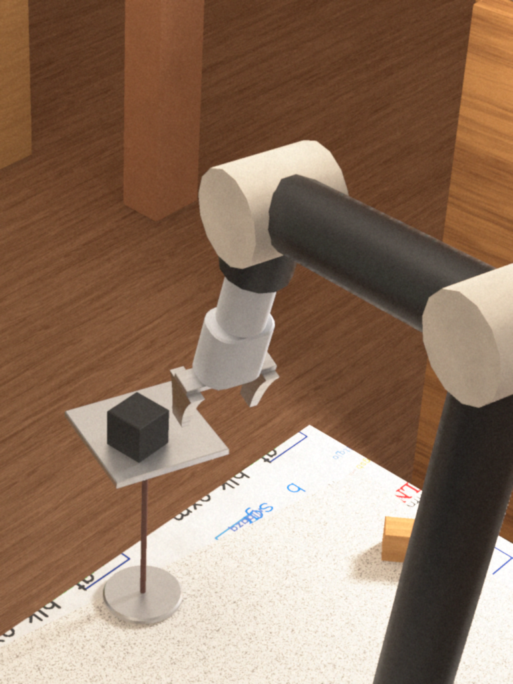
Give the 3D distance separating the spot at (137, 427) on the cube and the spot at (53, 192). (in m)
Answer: 2.04
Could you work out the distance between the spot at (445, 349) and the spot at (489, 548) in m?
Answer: 0.19
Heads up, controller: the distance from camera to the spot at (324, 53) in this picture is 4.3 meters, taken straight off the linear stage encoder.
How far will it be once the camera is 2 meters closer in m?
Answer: 2.3
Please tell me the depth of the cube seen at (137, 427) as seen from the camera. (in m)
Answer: 1.77
